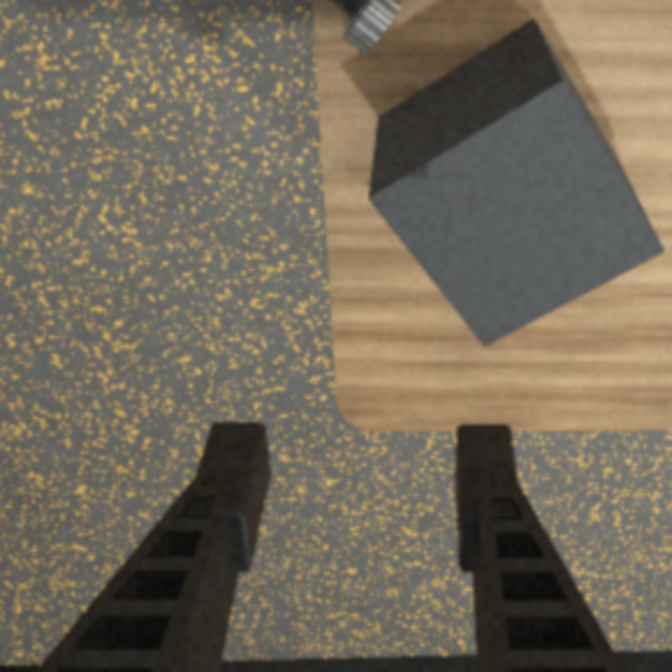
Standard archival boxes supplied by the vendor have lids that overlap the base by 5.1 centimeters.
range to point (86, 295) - 31.9 centimeters
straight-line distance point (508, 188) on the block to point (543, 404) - 14.1 centimeters
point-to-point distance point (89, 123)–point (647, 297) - 20.4 centimeters
